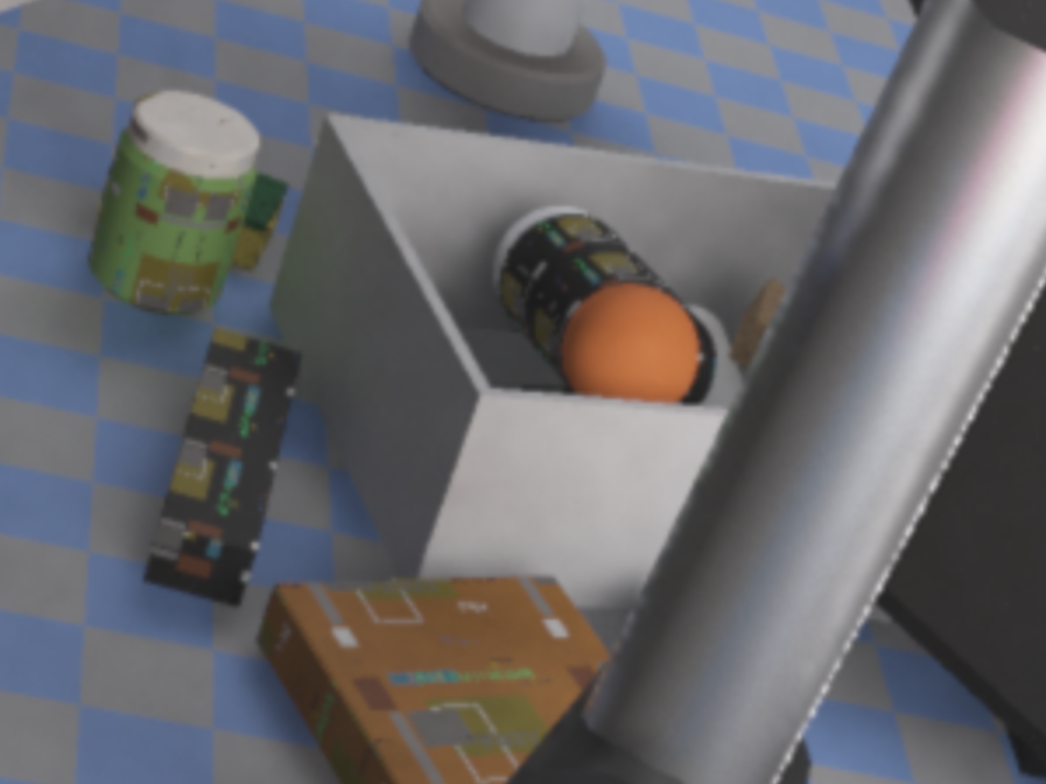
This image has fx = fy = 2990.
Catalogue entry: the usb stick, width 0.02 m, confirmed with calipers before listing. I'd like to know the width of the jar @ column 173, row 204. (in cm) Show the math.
Depth ≈ 154.6 cm
Endpoints: (109, 184), (240, 222)
Size in pixels = sqrt((240 - 109)^2 + (222 - 184)^2) = 136 px
True size = depth * size in pixels / focal length = 154.6 * 136 / 2990 = 7.0 cm
